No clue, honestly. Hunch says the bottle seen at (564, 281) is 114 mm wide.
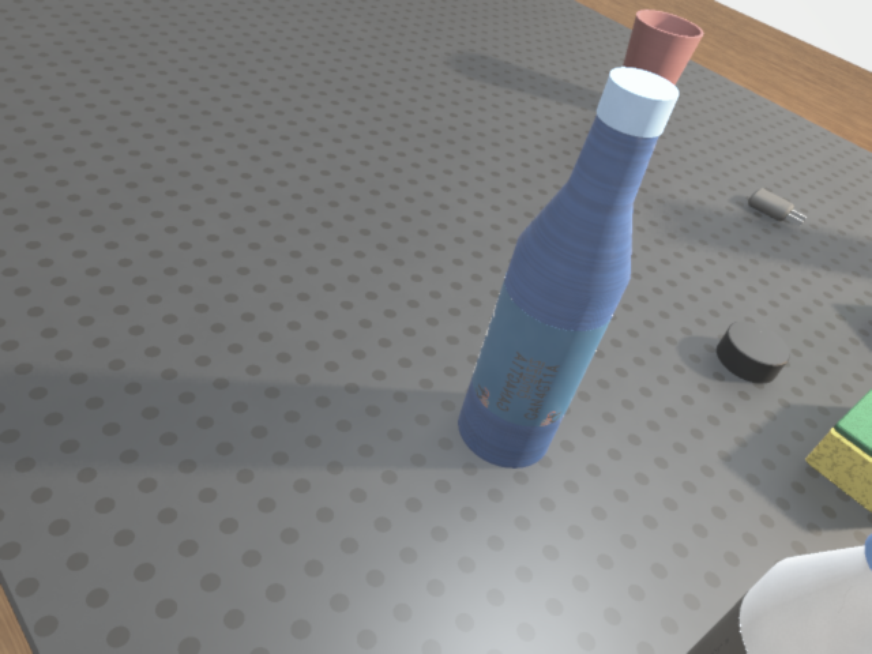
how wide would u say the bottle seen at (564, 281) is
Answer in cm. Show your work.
Distance: about 35.0 cm
Opposite edges: (514, 249), (625, 286)
Span in the image = sqrt((625 - 514)^2 + (286 - 249)^2) = 117 px
Focal length: about 710 px
Actual span = distance * span in the image / focal length = 35.0 * 117 / 710 = 5.8 cm
